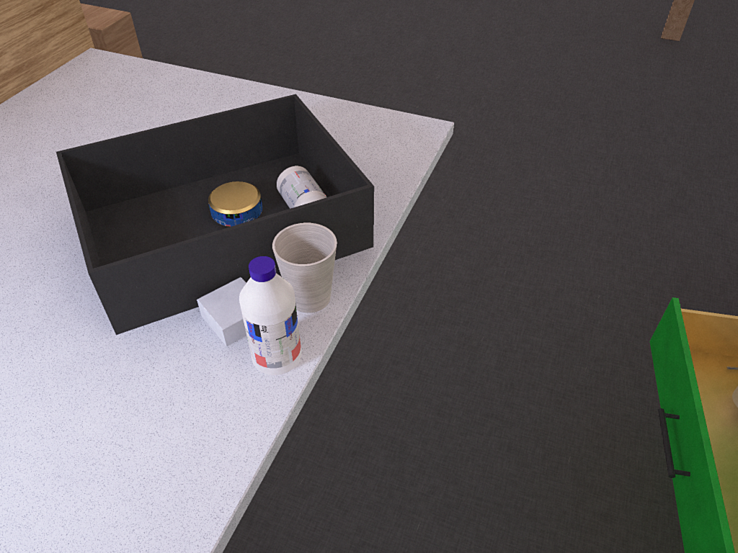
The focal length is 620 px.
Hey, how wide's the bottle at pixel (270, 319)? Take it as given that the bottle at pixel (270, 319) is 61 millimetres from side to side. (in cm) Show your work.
Physical span = 6.1 cm (from the question)
There's nothing to calculate: the width is 6.1 cm.
